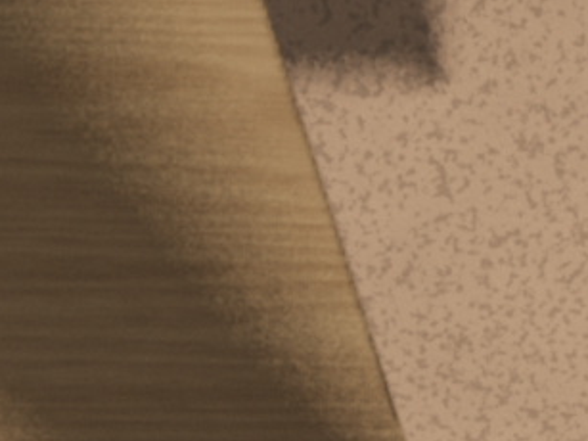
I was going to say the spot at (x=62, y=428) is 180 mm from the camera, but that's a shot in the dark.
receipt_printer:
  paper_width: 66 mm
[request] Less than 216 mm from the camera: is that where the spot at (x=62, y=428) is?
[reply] Nope
